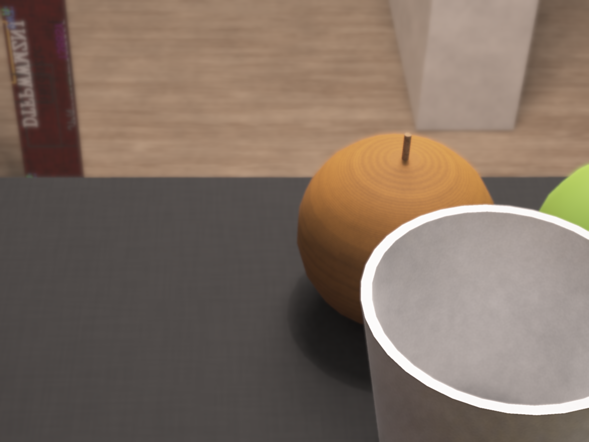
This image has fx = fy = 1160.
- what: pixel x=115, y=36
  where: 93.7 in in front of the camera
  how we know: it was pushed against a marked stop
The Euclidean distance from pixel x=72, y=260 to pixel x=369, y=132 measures 65.5 in.
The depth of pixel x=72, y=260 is 20.4 in.
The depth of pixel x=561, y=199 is 17.8 in.
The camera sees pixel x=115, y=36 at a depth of 93.7 in.
